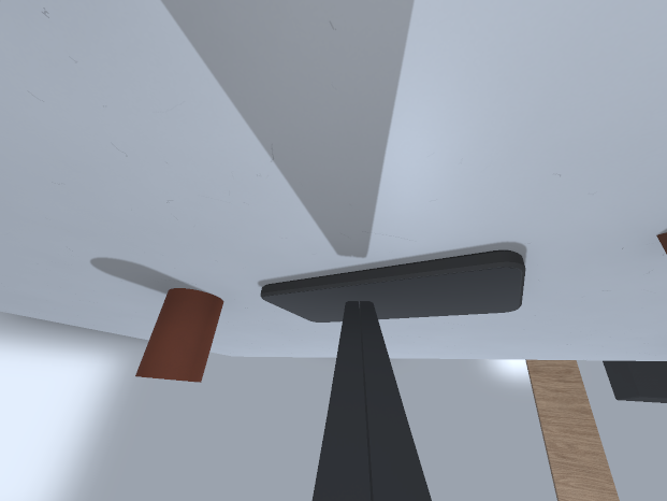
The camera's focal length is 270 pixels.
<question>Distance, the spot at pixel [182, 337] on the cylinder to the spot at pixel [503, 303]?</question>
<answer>20.4 cm</answer>
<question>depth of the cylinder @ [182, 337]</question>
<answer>Somewhere near 18.6 cm.</answer>
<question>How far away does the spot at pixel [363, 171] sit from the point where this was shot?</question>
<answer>That's 8.3 cm.</answer>
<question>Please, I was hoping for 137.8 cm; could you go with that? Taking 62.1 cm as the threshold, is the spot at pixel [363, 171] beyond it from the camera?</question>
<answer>No.</answer>
